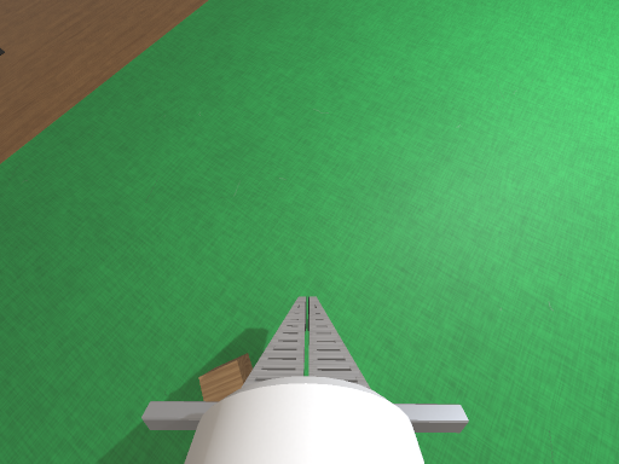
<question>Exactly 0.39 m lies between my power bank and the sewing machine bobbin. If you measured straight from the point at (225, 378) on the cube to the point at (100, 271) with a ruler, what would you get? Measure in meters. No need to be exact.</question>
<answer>0.14 m</answer>
